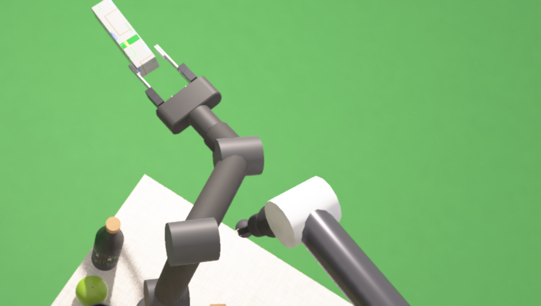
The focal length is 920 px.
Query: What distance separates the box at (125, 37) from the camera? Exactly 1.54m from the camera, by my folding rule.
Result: 1.54m.
